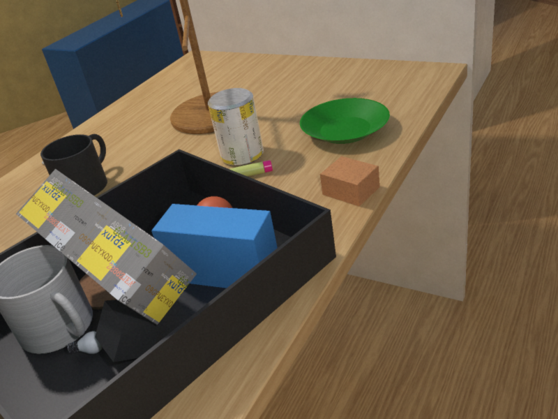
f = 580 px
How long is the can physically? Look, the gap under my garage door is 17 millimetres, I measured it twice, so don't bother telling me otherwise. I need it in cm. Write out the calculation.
Depth ≈ 95.2 cm
Endpoints: (228, 89), (245, 164)
Apparent span = sqrt((245 - 228)^2 + (164 - 89)^2) = 77 px
True span = depth * apparent span / focal length = 95.2 * 77 / 580 = 12.6 cm
